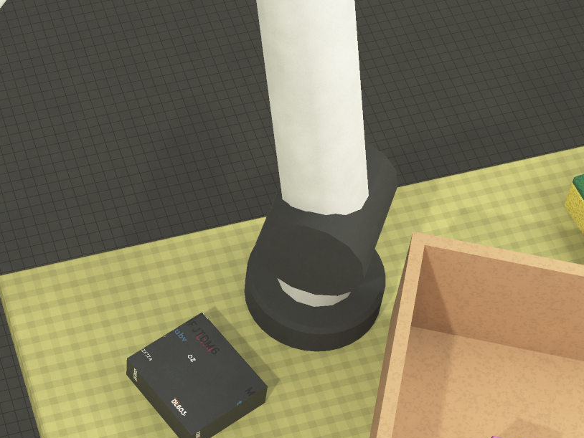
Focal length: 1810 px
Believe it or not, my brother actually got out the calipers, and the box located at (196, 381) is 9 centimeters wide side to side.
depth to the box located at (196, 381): 161 centimeters
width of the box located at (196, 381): 9 centimeters
